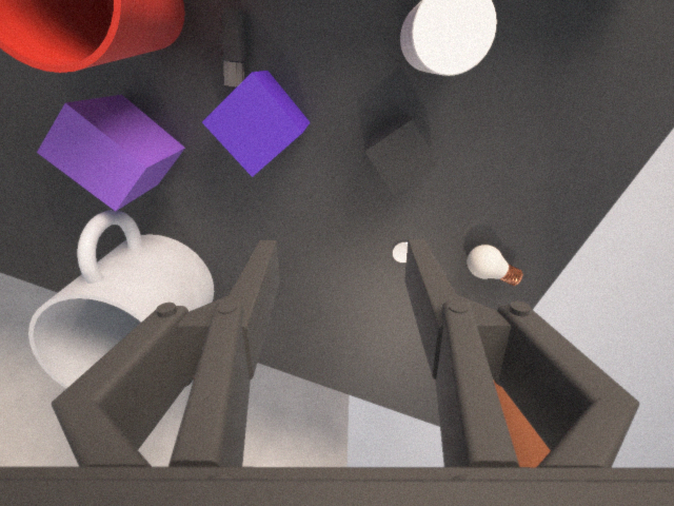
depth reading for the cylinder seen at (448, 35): 0.2 m.
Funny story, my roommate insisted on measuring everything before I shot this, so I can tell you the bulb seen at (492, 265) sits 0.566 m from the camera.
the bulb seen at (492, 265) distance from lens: 0.566 m.
